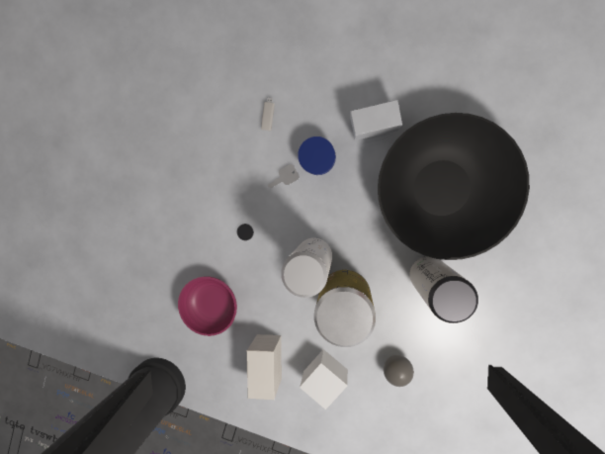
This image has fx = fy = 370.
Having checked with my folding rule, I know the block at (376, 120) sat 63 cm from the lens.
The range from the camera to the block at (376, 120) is 63 cm.
